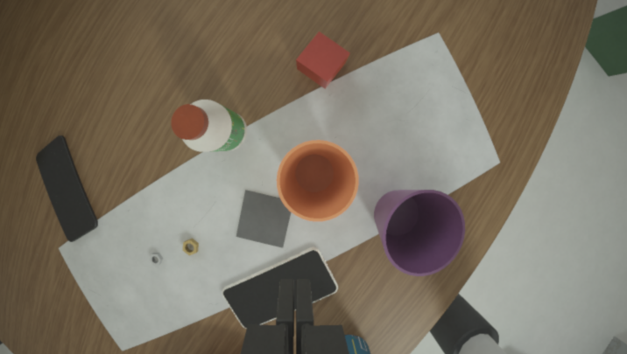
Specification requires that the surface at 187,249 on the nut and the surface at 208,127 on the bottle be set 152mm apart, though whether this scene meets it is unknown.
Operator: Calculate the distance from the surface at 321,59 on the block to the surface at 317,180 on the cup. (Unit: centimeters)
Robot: approximately 14.5 centimeters
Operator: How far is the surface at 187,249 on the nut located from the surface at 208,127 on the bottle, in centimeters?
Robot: approximately 20.6 centimeters
